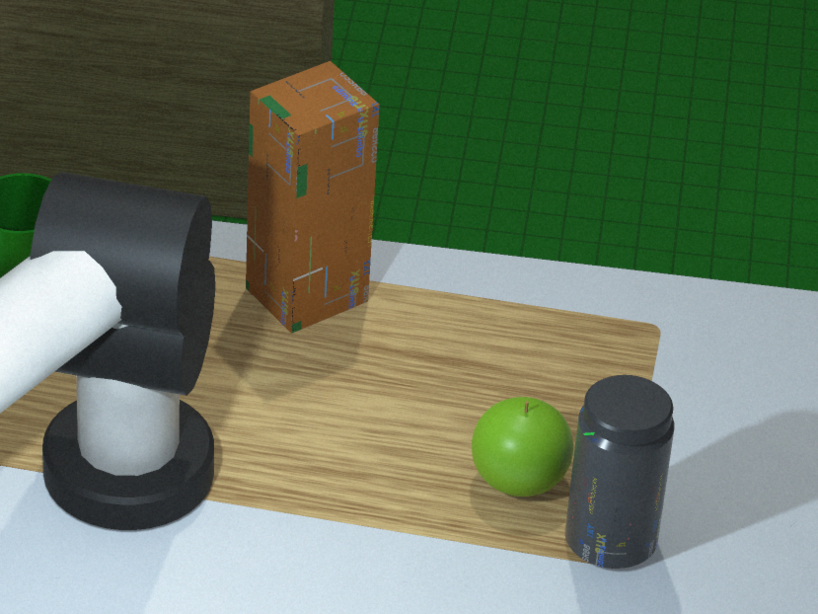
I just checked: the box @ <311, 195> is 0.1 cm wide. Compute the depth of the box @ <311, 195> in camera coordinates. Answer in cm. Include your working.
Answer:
0.1 cm can't be right, so I'll go by the picture.
Physical size ~ 10.2 cm
Endpoints: (247, 195), (373, 198)
Apparent size = sqrt((373 - 247)**2 + (198 - 195)**2) = 126 px
Focal length ~ 3180 px
Distance = focal length * physical size / apparent size = 3180 * 10.2 / 126 = 257.4 cm
